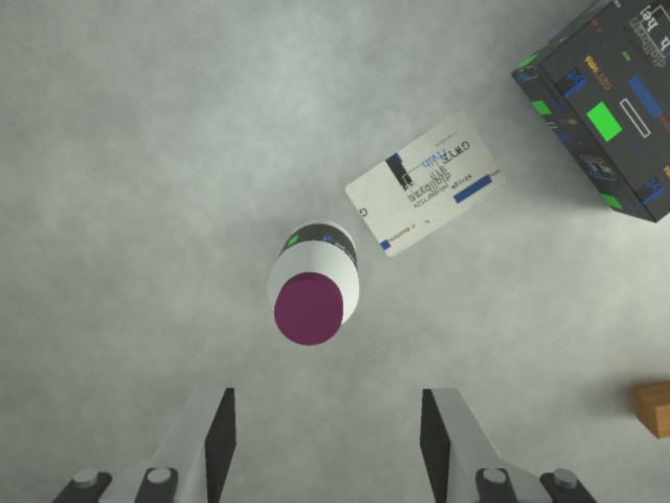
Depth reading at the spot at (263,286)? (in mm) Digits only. 338
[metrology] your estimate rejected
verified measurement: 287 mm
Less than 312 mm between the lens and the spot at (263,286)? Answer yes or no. Yes.
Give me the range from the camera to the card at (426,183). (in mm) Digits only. 272
